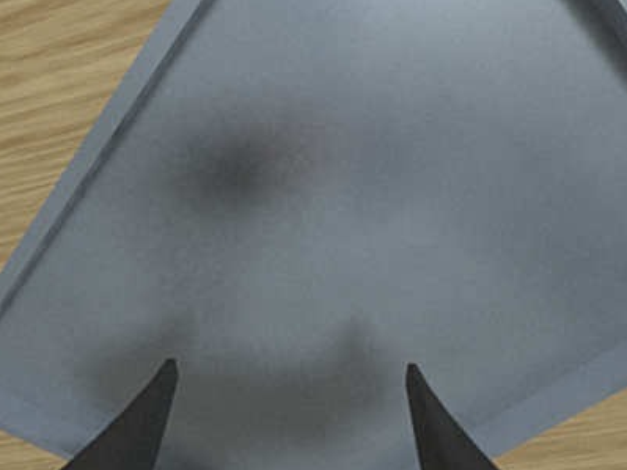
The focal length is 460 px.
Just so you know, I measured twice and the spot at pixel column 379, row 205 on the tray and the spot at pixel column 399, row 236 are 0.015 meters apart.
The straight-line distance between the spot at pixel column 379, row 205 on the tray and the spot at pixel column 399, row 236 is 0.015 meters.
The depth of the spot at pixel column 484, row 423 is 0.216 meters.
